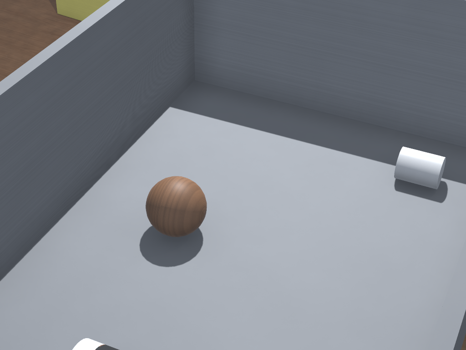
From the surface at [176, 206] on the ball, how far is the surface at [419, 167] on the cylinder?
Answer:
25.6 centimeters
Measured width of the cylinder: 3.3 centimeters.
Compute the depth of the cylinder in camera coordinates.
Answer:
84.5 centimeters
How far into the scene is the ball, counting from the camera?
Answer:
75.7 centimeters
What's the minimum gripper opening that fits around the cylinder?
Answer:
3.3 centimeters
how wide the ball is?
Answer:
5.6 centimeters
